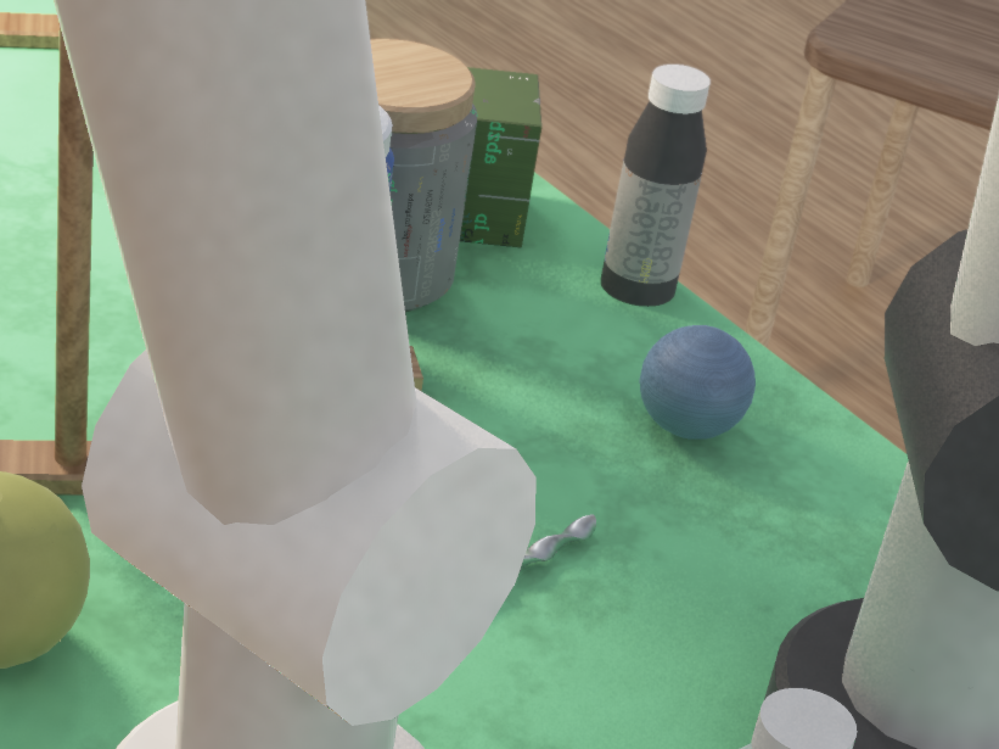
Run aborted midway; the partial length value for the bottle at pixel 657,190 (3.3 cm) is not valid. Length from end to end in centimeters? 13.3
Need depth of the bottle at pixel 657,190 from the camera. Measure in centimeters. 110
